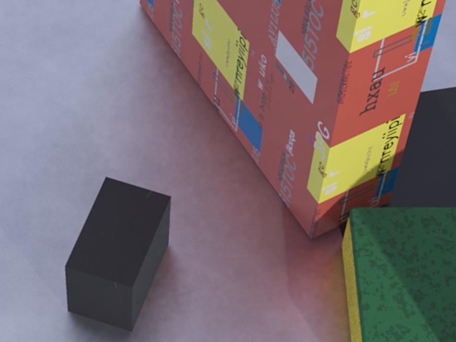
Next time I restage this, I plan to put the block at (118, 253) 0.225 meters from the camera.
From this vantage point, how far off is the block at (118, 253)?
around 0.75 meters
